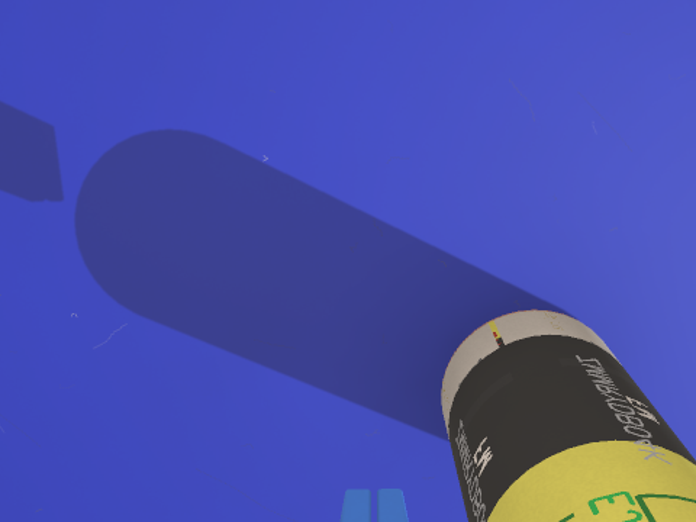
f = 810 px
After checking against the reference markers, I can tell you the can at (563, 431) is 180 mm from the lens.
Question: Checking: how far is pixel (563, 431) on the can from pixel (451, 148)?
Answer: 95 mm

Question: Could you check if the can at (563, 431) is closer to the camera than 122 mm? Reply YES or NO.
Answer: NO

